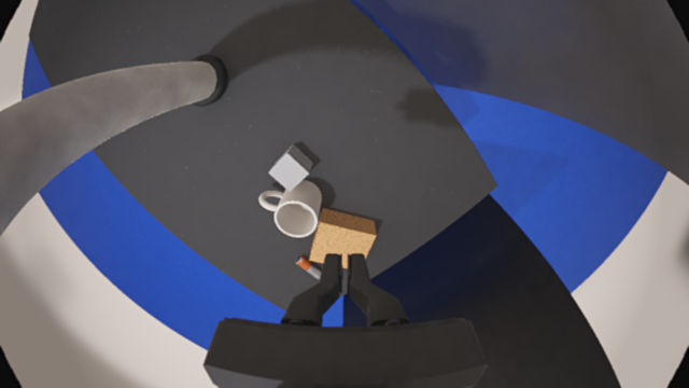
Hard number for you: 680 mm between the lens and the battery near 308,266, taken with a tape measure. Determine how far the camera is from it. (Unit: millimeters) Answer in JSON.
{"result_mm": 680}
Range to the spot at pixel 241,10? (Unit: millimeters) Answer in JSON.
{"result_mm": 369}
